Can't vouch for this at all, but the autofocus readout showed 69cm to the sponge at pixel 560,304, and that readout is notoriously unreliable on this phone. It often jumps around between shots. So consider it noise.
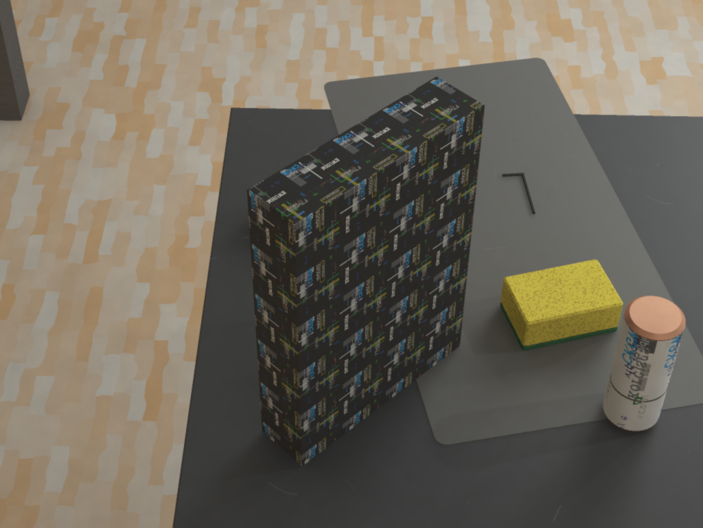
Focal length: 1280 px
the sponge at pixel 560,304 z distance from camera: 124.9cm.
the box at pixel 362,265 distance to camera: 104.8cm.
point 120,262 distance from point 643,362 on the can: 140.9cm.
